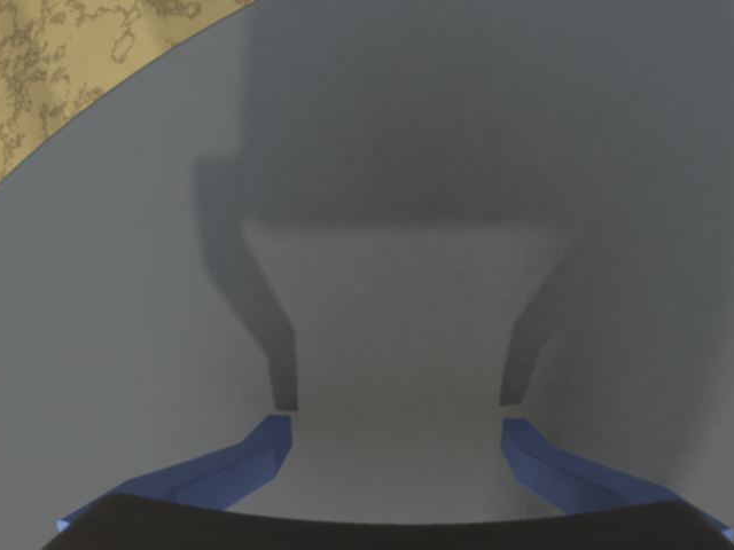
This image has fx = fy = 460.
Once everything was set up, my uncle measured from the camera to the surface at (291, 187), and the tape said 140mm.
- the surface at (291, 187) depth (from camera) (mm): 140
